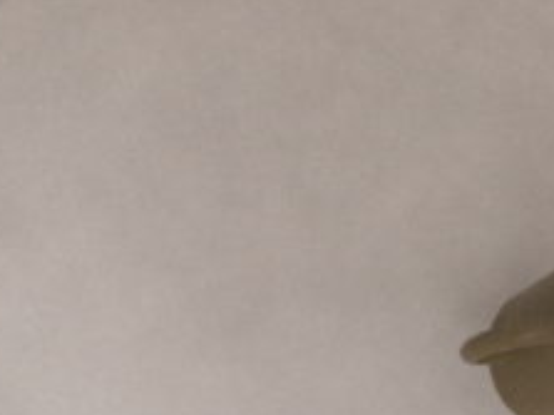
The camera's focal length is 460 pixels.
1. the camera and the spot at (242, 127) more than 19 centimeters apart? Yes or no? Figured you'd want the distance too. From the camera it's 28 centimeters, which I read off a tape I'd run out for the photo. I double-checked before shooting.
Yes
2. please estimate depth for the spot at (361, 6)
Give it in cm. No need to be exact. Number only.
35
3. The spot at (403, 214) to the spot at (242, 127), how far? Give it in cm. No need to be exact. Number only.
11
